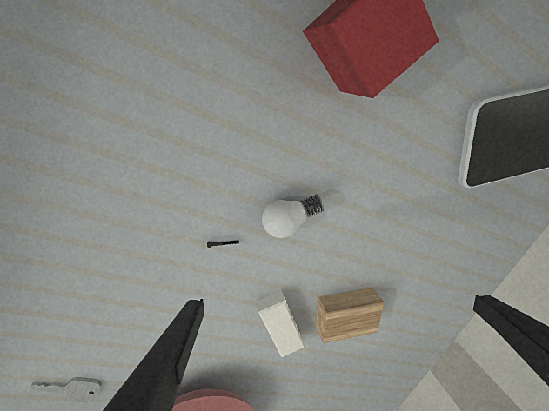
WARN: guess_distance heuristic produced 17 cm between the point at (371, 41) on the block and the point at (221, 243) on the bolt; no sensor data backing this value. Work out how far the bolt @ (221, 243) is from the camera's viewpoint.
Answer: 22 cm
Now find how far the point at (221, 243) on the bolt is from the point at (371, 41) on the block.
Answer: 15.5 cm
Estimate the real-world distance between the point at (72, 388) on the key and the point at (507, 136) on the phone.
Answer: 39.8 cm
